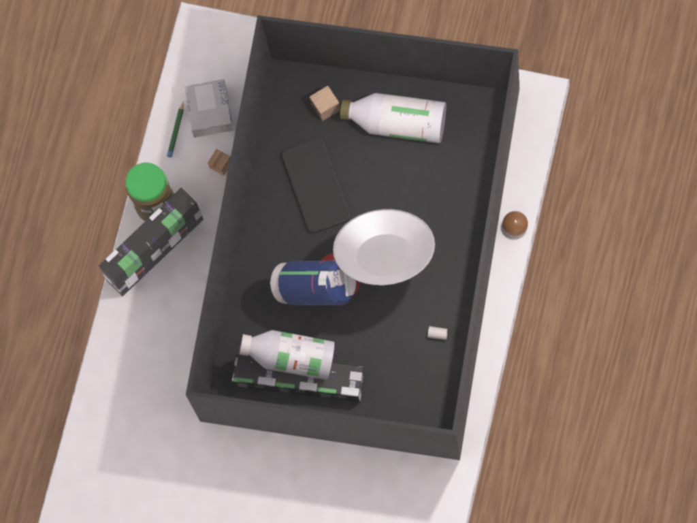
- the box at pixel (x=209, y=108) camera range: 429 centimeters
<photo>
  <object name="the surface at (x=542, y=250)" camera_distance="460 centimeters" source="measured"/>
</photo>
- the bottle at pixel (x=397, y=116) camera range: 399 centimeters
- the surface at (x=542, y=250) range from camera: 460 centimeters
